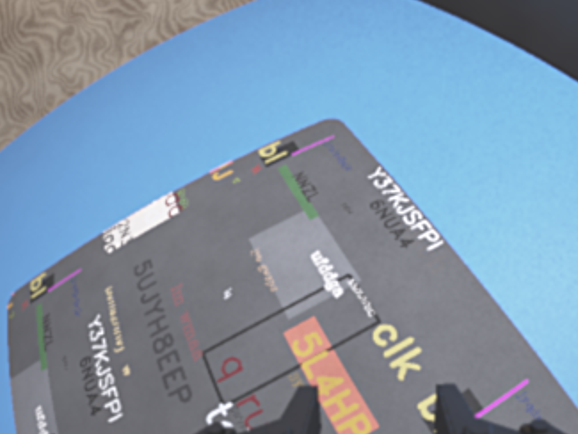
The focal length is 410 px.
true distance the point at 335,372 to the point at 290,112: 0.207 m.
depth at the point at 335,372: 0.186 m.
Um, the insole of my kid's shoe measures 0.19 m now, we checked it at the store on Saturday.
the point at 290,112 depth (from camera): 0.321 m.
